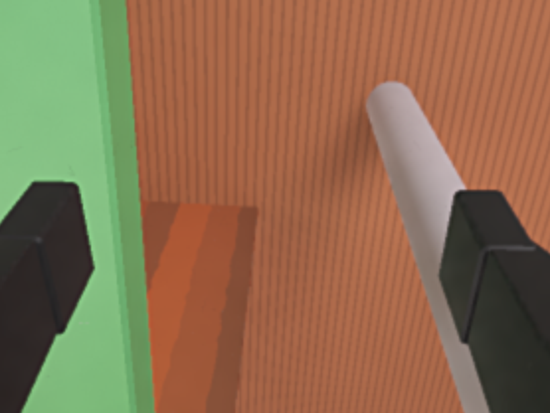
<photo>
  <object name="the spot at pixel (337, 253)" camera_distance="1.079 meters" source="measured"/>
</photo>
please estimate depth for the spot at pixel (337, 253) 1.079 meters
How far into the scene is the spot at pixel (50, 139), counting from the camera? 0.147 meters
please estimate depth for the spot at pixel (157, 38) 0.889 meters
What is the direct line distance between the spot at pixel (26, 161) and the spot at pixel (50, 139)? 0.01 meters
